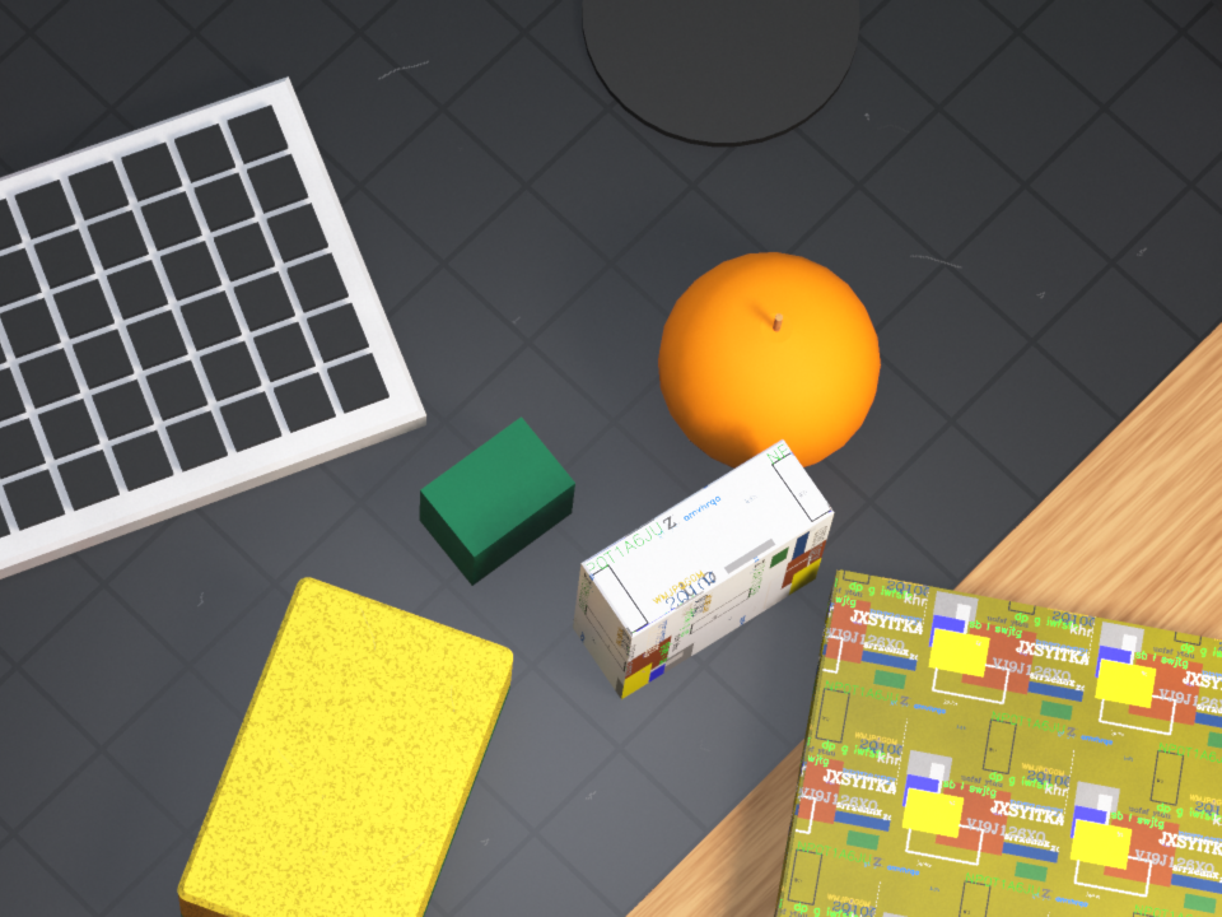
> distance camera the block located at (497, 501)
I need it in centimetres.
167 cm
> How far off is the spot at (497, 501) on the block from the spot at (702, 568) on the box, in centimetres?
8 cm
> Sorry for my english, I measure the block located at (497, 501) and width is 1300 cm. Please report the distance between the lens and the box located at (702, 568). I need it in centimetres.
162 cm
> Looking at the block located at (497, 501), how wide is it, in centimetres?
It looks closer to 5 cm, so I'd double-check that 1300 cm.
